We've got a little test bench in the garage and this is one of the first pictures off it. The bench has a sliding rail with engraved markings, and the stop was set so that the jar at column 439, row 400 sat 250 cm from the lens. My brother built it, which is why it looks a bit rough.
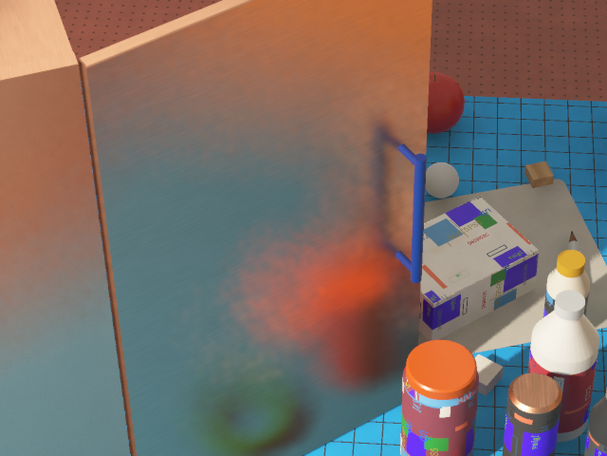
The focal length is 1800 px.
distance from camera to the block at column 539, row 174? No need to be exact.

The camera is 306 cm from the block at column 539, row 174.

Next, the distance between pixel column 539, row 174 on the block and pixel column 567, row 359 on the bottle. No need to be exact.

58 cm

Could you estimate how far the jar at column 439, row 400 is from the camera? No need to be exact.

The depth is 250 cm.

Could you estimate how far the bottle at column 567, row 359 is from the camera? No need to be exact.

255 cm from the camera.

